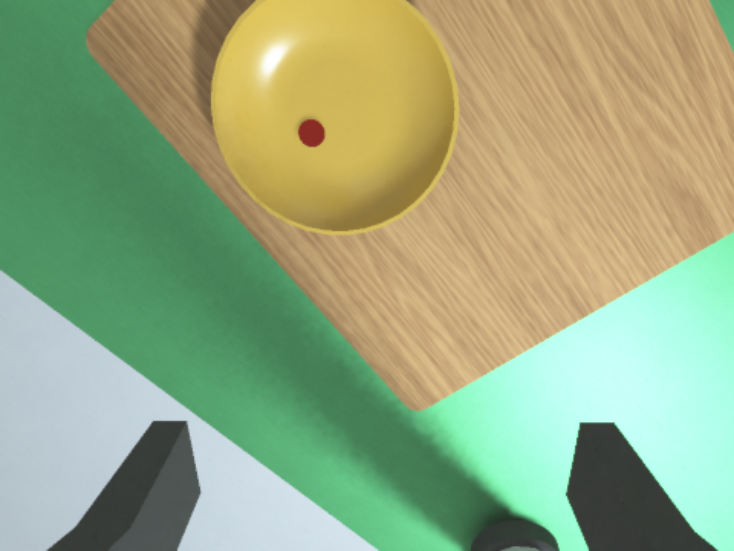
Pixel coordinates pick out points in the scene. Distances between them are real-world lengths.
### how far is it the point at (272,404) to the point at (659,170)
36.9 cm.

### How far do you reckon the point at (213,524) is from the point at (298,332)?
141.6 cm.

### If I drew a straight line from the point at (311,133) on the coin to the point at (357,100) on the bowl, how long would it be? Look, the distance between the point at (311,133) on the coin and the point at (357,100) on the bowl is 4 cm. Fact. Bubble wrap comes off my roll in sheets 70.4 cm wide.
4 cm.

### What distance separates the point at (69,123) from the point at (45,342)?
120.2 cm.

